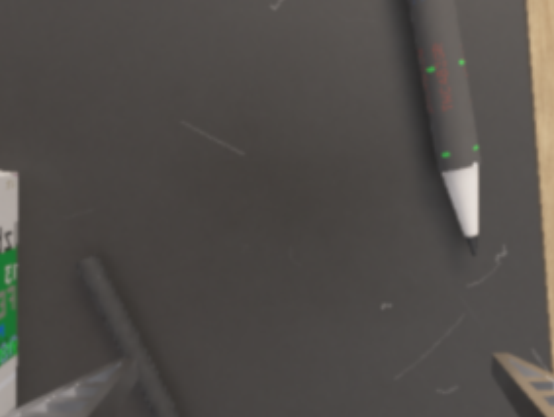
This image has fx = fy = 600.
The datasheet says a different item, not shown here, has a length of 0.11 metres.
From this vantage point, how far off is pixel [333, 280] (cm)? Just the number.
17.9
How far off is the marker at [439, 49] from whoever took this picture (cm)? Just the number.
15.8
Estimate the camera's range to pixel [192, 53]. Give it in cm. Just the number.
17.3
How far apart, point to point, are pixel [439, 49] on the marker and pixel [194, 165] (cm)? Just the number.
7.4
